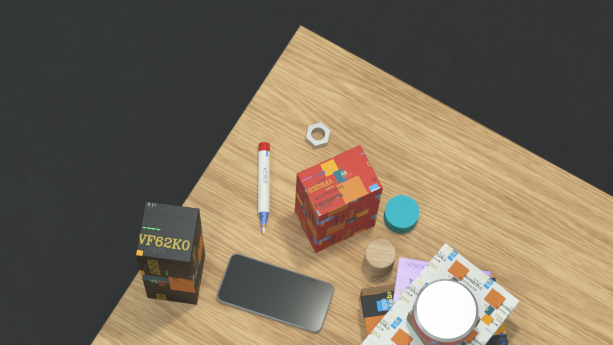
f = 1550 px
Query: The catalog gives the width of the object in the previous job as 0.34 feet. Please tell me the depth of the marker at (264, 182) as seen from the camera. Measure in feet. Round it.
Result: Its depth is about 7 feet.
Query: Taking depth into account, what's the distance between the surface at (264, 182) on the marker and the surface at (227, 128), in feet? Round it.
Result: Estimated: 3 feet.
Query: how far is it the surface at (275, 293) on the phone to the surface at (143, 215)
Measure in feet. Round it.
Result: They're about 1 foot apart.
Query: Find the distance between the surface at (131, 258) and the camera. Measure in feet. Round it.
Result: The depth is 10 feet.
